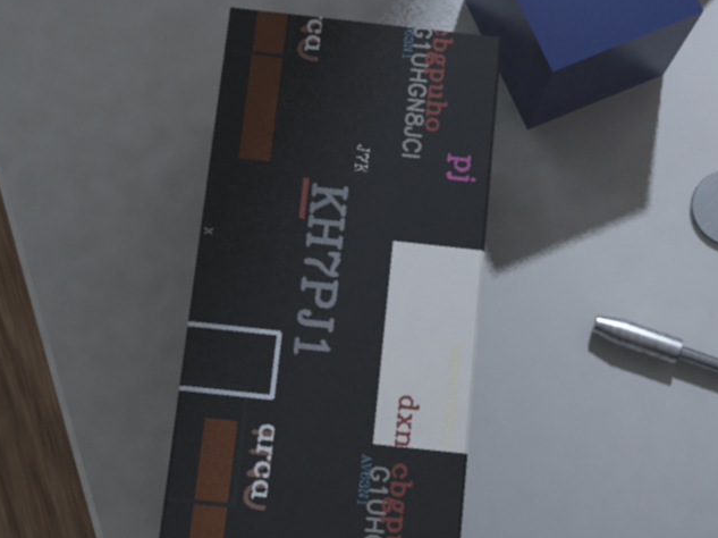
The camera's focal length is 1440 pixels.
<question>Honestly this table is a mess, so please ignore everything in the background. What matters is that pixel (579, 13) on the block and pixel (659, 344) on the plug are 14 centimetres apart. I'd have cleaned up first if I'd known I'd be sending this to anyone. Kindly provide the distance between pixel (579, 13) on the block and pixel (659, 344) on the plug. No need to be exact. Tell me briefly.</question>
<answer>I'll go with the given 14 centimetres.</answer>
